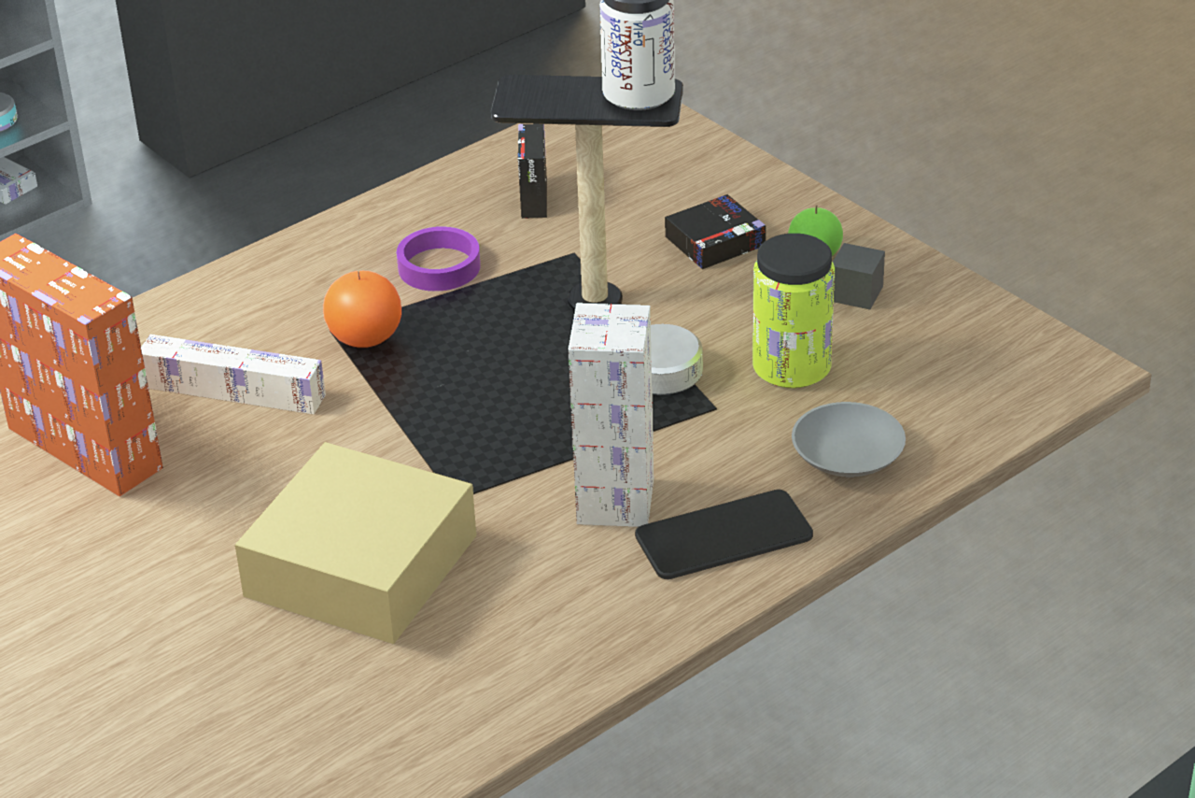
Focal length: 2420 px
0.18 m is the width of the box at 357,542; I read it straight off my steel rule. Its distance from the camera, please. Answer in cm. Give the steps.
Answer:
Physical size = 18.0 cm (given)
Opposite edges: (264, 511), (450, 569)
Size in pixels = sqrt((450 - 264)^2 + (569 - 511)^2) = 195 px
Distance from the camera = focal length * physical size / size in pixels = 2420 * 18.0 / 195 = 223.4 cm
